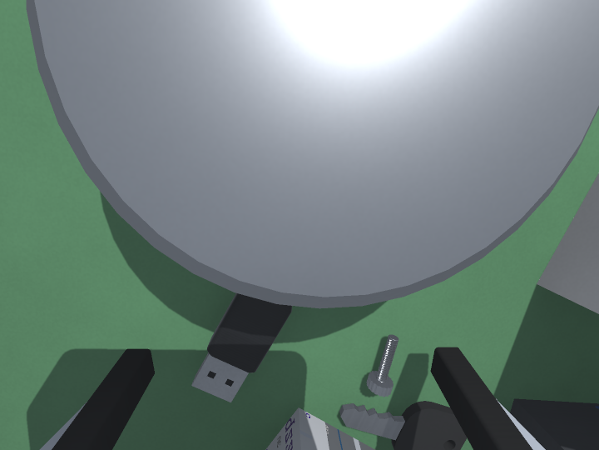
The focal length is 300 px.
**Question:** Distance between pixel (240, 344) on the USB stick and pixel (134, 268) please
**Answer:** 35 millimetres

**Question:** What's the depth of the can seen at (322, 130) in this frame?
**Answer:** Approximately 42 millimetres.

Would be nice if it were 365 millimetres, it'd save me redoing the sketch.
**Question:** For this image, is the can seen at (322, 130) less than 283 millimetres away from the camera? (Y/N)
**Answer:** Y

